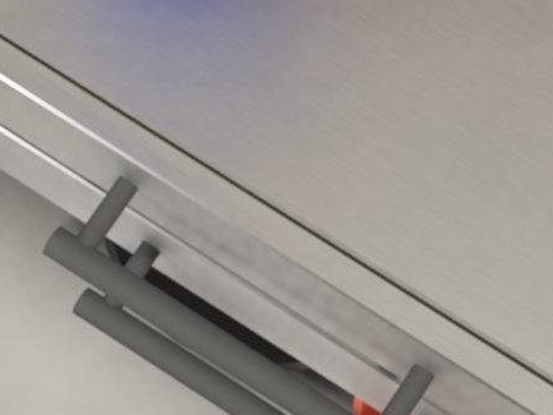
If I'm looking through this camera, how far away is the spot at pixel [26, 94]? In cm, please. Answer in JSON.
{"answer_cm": 97}

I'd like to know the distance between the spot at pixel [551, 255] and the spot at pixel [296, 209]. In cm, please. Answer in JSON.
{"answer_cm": 8.1}

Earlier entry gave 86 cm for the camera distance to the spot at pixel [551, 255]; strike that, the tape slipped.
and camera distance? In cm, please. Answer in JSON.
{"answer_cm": 93.5}

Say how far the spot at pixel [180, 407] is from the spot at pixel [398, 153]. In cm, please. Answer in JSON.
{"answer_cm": 26.3}

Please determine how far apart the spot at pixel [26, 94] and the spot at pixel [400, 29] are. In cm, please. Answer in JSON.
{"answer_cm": 12.3}

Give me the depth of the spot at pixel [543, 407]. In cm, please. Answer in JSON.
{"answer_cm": 93.2}

